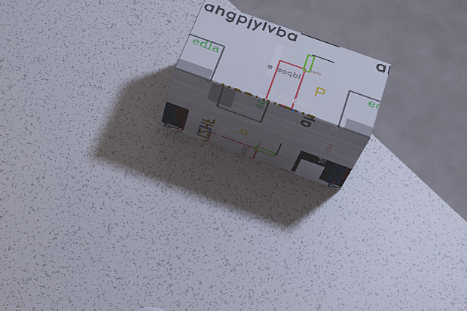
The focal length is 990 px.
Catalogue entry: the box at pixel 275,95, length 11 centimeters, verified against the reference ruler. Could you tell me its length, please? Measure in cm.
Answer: 11 centimeters.
